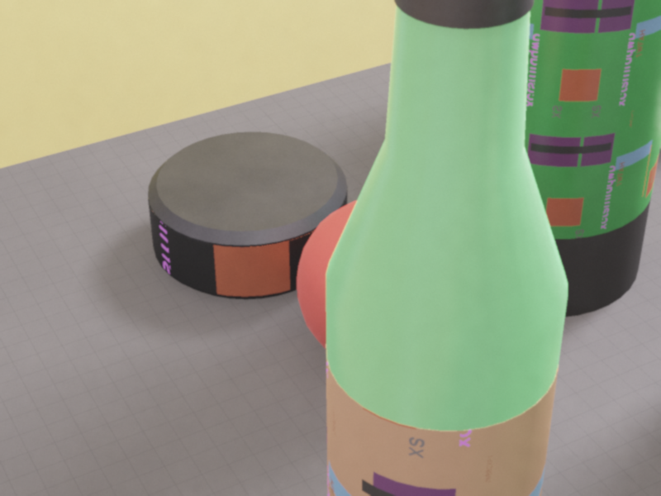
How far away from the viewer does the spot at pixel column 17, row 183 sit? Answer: About 0.604 meters.
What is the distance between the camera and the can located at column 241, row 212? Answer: About 0.522 meters.
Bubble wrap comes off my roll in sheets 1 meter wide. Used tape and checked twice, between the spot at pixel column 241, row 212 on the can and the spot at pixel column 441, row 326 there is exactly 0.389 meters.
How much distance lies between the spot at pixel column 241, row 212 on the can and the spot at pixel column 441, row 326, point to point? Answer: 0.389 meters.
